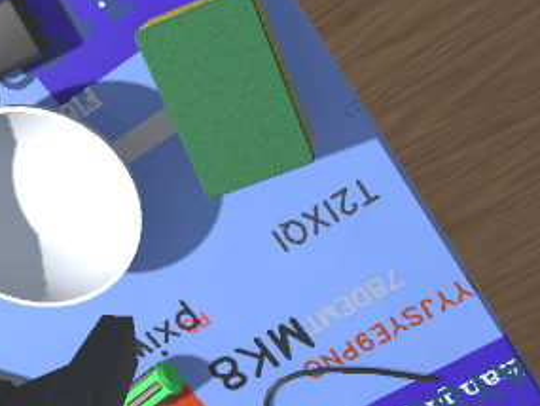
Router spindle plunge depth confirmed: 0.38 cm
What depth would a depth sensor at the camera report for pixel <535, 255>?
122.5 cm
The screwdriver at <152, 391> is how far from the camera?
46.9 cm
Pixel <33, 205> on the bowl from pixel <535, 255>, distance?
98.8 cm
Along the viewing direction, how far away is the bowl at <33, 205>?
44.2 cm
